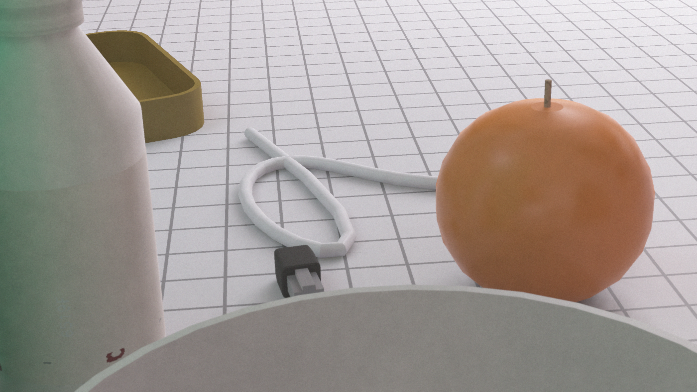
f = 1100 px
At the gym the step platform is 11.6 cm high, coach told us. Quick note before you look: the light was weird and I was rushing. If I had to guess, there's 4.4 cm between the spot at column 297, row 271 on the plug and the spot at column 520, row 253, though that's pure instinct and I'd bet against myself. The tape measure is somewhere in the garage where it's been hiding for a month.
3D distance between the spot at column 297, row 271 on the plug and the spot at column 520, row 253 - 9.1 cm.
